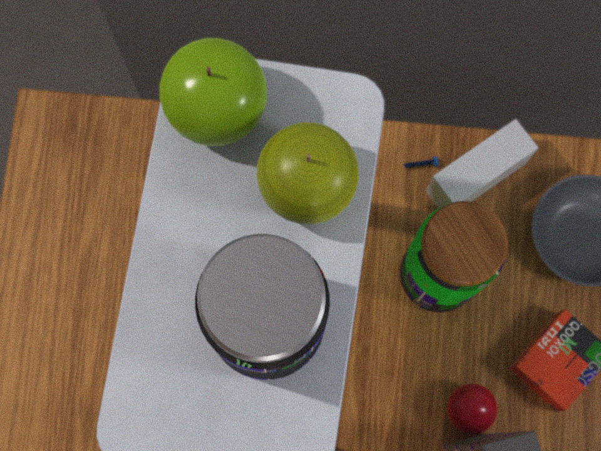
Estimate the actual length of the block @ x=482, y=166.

102 millimetres.

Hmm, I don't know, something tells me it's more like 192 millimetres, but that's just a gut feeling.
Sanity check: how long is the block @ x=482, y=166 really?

102 millimetres.

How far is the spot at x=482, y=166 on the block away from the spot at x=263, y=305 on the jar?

413 millimetres.

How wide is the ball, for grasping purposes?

42 millimetres.

